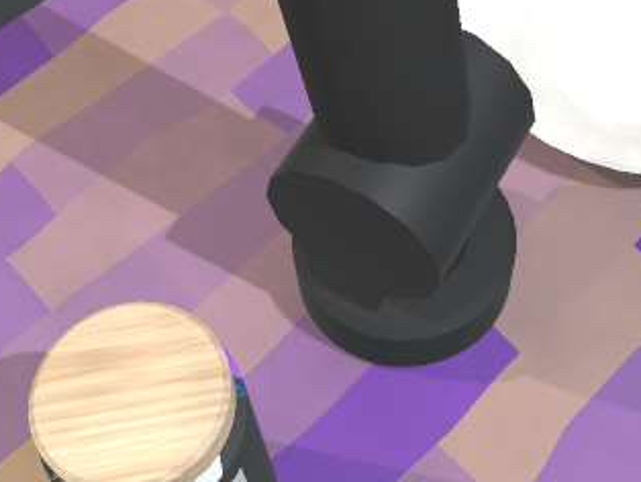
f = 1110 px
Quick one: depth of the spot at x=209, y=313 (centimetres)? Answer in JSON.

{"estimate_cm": 47.6}

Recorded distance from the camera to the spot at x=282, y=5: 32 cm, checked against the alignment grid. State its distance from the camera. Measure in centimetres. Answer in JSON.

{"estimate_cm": 32}

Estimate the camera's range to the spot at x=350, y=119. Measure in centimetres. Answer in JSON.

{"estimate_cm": 34.8}

